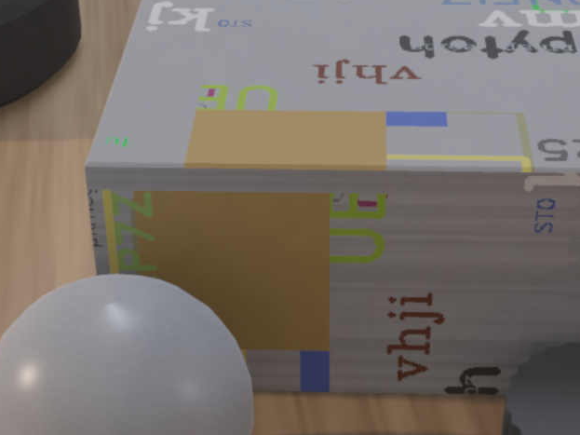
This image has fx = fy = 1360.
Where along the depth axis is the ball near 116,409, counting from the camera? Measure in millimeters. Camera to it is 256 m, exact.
Roughly 256 millimeters. The 256 m figure must have the wrong number or unit.

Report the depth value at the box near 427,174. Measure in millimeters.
The camera is 295 millimeters from the box near 427,174.

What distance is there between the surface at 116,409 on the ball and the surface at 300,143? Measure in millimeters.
Roughly 79 millimeters in a straight line.

